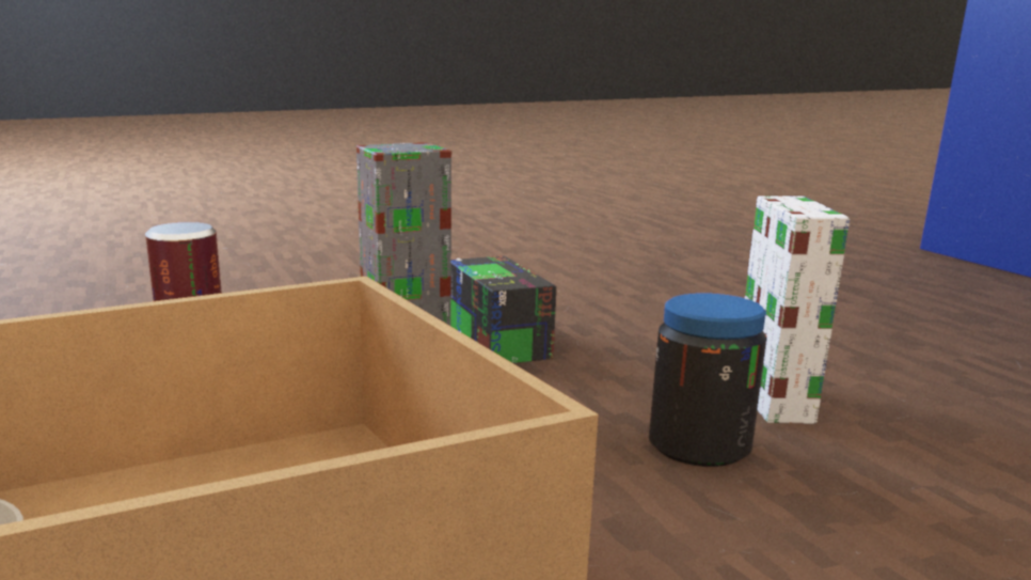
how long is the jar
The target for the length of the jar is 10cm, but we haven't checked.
About 12.2cm
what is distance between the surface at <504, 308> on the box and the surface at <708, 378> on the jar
About 25.4cm
